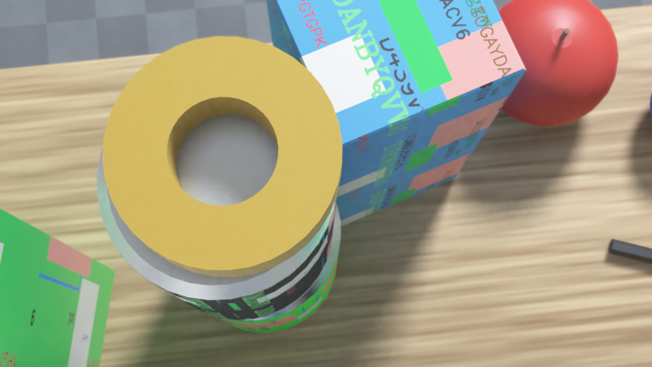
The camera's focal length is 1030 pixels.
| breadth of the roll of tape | 7 centimetres |
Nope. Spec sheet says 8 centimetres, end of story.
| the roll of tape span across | 8 centimetres |
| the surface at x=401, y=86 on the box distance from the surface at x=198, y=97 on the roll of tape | 9 centimetres |
